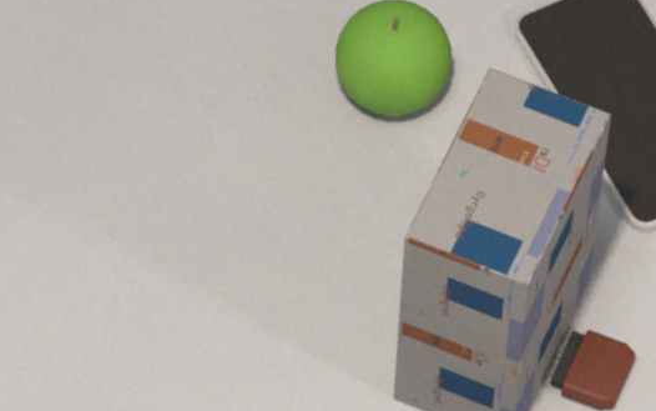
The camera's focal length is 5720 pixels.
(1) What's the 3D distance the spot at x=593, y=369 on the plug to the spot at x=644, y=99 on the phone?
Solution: ~0.16 m
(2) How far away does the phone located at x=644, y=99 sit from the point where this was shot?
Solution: 2.99 m, roughly.
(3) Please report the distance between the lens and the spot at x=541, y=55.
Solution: 3 m, roughly.
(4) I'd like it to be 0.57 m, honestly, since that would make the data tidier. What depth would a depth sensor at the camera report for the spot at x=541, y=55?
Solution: I'd estimate 3 m.
